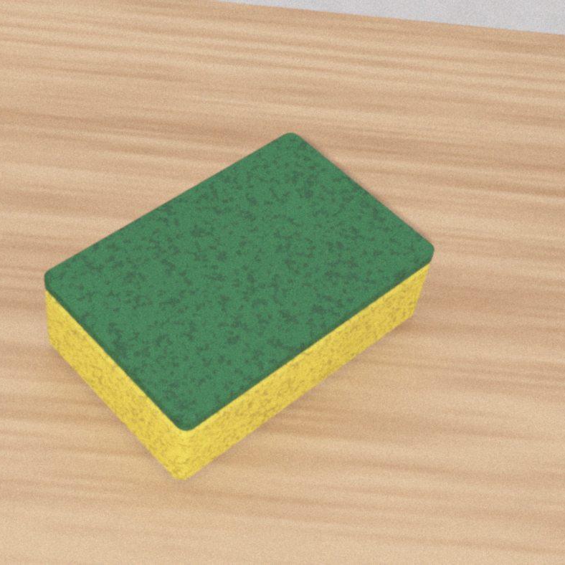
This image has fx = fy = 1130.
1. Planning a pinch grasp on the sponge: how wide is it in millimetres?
~71mm.
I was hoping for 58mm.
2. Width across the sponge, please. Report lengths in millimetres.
~71mm.
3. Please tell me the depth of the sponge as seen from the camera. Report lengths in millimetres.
~324mm.
